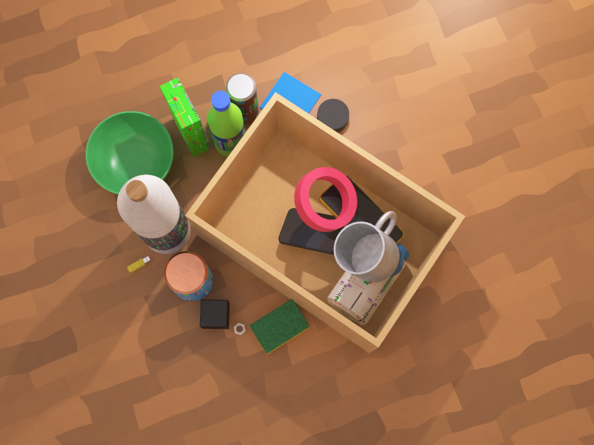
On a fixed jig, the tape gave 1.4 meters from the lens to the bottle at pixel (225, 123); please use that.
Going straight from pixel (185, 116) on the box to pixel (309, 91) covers 0.29 meters.
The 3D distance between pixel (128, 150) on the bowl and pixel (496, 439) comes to 0.84 meters.
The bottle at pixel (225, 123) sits 1.4 meters from the camera.
